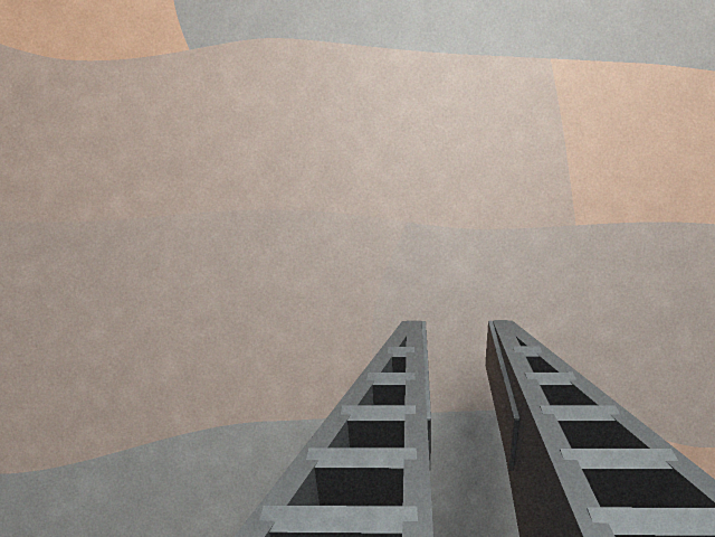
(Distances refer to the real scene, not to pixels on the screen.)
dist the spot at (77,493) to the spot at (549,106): 15.4 cm
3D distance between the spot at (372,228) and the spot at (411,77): 4.8 cm
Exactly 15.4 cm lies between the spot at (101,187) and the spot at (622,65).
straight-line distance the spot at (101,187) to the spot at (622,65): 15.4 cm
